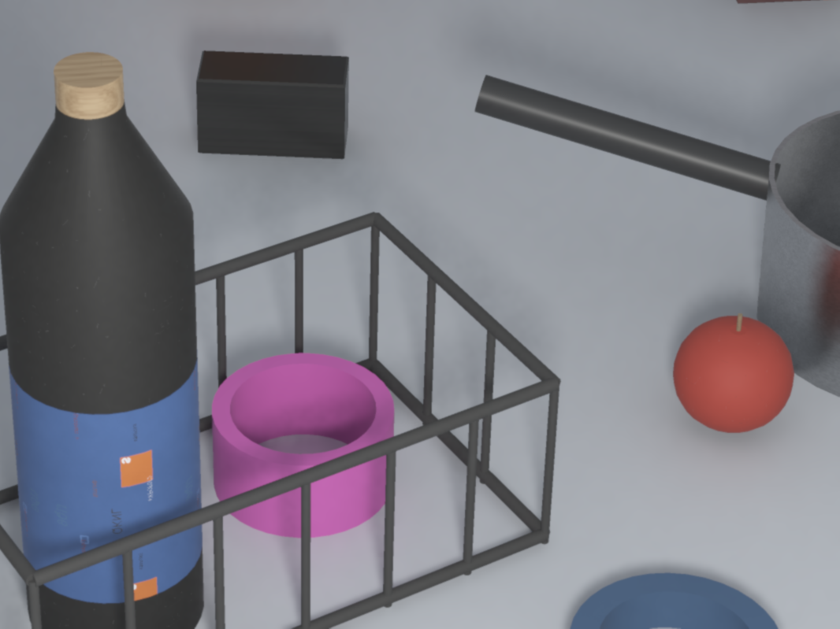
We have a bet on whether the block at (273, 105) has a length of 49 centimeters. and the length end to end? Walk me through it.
Depth: about 170.0 cm
Opposite edges: (197, 101), (347, 107)
Span in the image = sqrt((347 - 197)^2 + (107 - 101)^2) = 150 px
Focal length: about 2780 px
Physical span = depth * span in the image / focal length = 170.0 * 150 / 2780 = 9.2 cm
